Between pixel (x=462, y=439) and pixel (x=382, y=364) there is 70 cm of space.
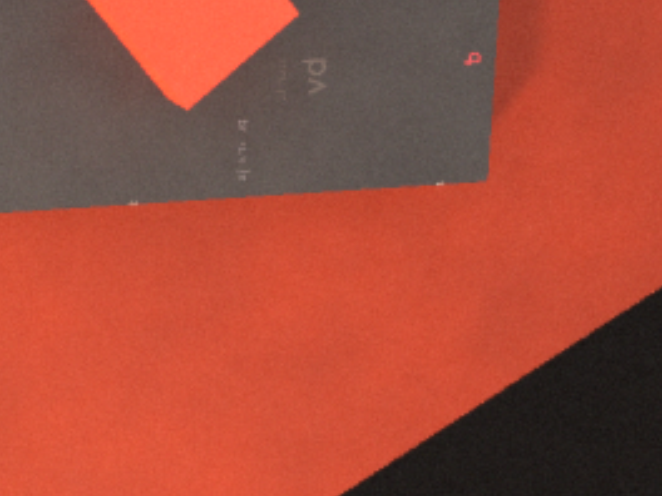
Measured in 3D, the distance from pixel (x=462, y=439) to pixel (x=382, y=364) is 70 cm.
